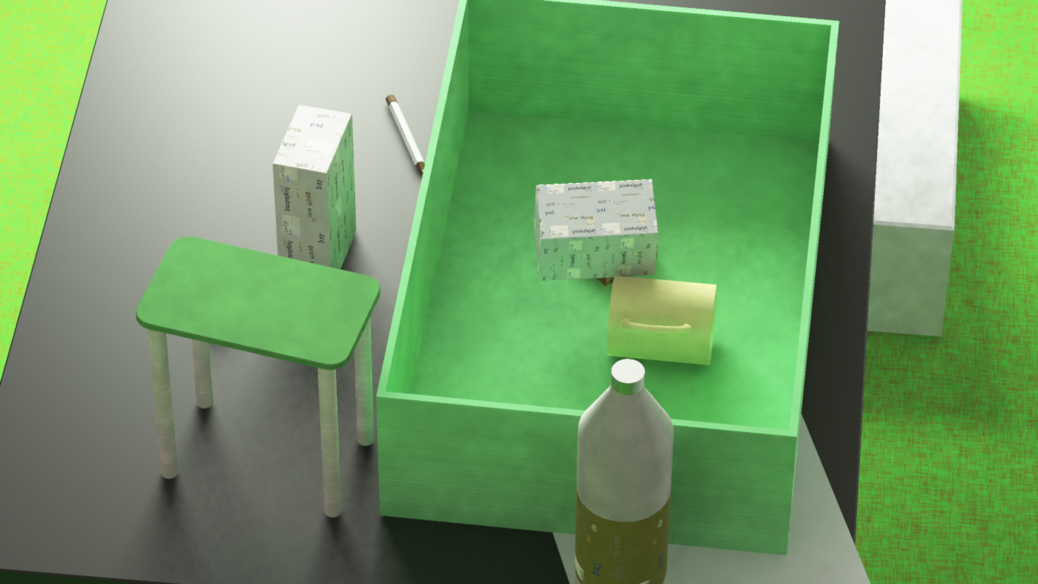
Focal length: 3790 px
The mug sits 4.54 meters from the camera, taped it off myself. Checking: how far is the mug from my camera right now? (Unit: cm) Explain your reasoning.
Distance ≈ 454.0 cm (your figure)
Answer: 454.0 cm
